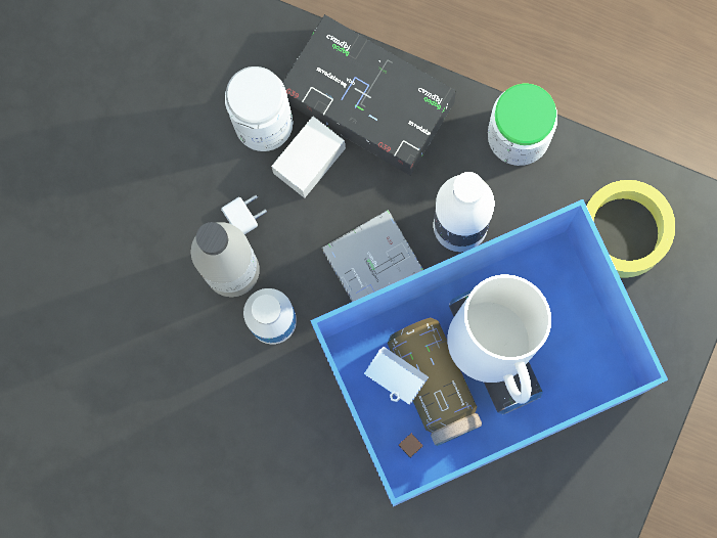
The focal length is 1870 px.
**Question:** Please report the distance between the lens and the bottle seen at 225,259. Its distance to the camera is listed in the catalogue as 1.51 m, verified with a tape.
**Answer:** 1.51 m

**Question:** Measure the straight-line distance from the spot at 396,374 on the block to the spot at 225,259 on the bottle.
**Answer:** 0.18 m

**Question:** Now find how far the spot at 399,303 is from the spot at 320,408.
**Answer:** 0.11 m

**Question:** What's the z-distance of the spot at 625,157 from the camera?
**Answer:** 1.66 m

